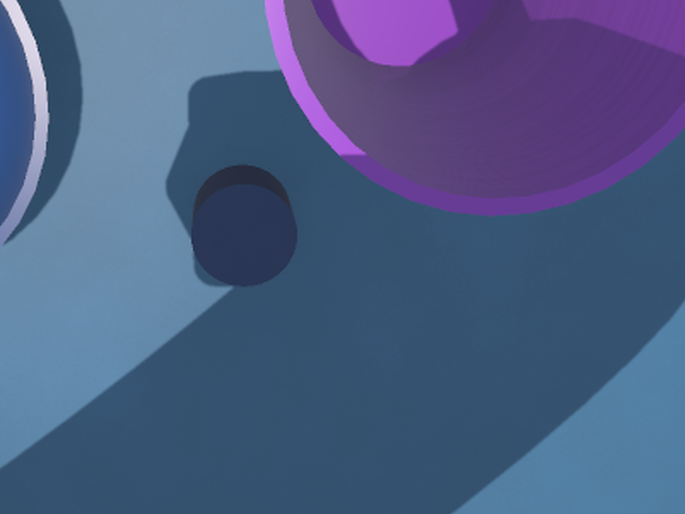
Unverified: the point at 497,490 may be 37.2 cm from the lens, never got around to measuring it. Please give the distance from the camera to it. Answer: The distance between the lens and the point at 497,490 is 30.8 cm.
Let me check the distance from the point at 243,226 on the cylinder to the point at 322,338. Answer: The vector from the point at 243,226 on the cylinder to the point at 322,338 has a length of 5.1 cm.
